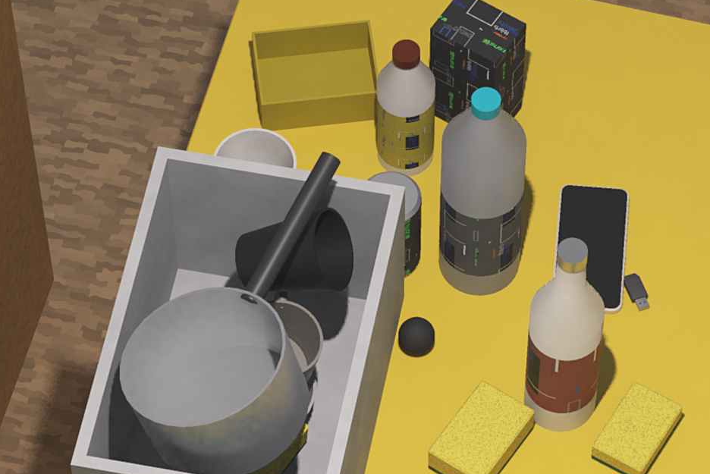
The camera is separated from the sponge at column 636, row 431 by 363 centimeters.
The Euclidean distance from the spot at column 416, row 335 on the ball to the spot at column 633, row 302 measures 25 centimeters.
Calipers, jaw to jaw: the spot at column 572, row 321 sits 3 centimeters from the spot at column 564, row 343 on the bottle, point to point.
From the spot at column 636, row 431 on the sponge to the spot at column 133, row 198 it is 150 centimeters.
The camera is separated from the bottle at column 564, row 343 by 362 centimeters.
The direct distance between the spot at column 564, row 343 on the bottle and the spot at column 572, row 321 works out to 3 centimeters.
